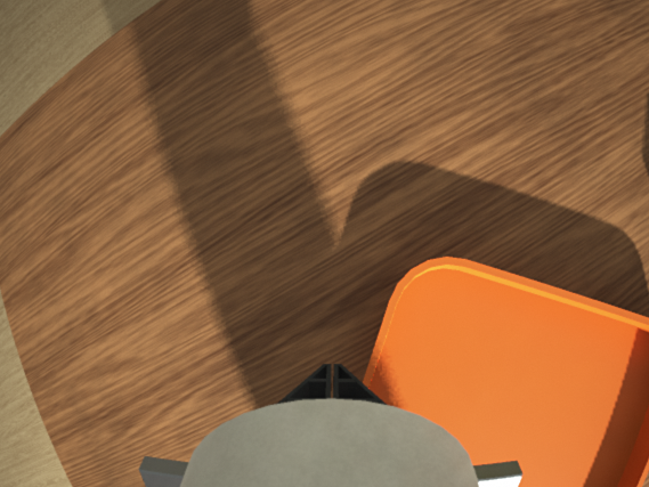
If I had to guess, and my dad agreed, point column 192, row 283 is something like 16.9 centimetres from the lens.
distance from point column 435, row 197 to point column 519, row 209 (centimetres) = 4.5
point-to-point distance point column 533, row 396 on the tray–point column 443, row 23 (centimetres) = 21.5
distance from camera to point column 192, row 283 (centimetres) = 22.8
